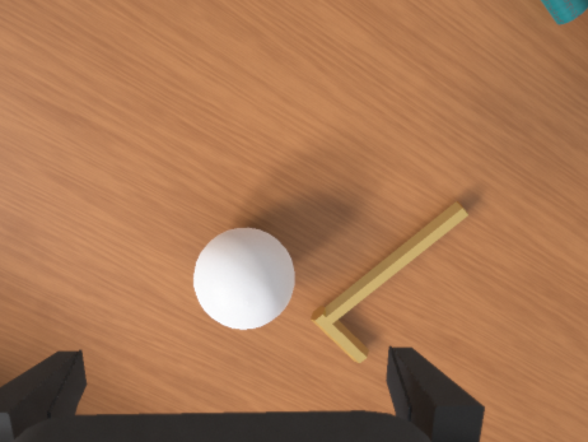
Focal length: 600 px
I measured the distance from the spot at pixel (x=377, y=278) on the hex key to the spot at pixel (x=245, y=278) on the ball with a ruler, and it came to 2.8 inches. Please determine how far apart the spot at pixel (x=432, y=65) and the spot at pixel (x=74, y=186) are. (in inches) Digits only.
6.3

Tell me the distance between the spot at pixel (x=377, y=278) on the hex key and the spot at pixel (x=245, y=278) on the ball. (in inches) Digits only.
2.8

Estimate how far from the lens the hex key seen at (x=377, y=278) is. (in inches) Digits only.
10.8

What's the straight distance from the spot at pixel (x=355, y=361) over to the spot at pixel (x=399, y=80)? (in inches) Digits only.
5.3

